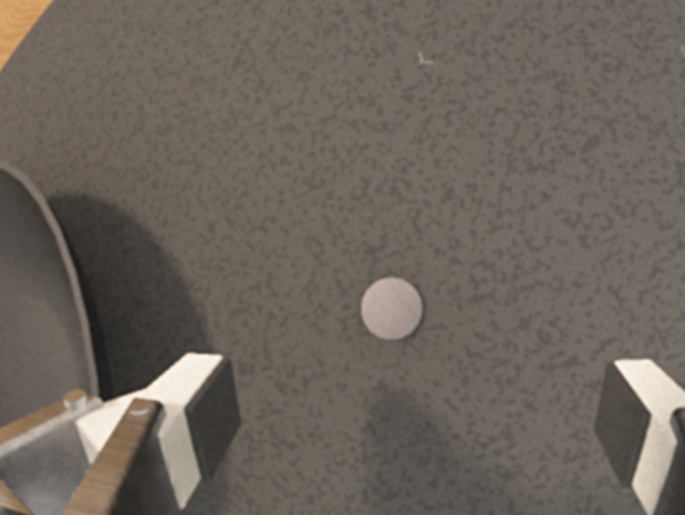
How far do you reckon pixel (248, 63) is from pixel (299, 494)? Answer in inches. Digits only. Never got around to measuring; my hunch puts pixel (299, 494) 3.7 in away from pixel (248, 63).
6.2
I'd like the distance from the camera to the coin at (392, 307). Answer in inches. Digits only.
5.9
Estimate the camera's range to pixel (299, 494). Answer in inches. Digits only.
6.1
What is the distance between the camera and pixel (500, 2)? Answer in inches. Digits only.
6.1
